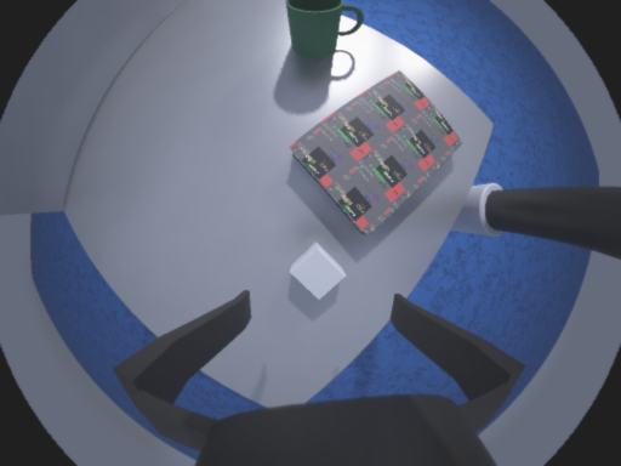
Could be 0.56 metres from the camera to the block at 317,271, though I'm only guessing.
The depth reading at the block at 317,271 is 0.233 metres.
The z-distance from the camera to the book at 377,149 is 0.226 metres.
